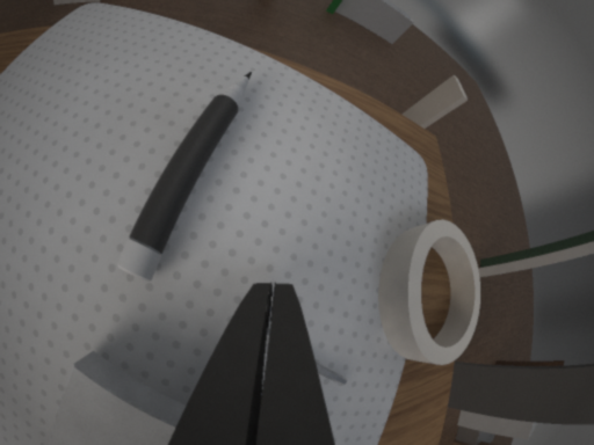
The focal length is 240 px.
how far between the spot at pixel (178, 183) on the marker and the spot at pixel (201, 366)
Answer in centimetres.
about 8 cm
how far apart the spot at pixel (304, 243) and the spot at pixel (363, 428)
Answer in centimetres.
about 12.5 cm
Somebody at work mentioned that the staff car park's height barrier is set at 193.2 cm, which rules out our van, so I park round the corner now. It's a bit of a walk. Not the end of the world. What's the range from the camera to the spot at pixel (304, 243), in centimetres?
about 12.7 cm
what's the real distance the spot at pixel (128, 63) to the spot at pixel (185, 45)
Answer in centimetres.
about 4.2 cm
